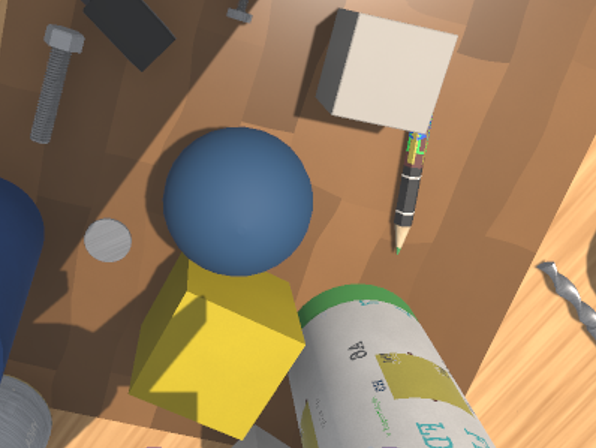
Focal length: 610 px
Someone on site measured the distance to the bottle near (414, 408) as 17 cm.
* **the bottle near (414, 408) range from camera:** 17 cm.
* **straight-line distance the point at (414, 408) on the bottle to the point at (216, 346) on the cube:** 6 cm.
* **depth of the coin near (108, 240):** 21.3 cm.
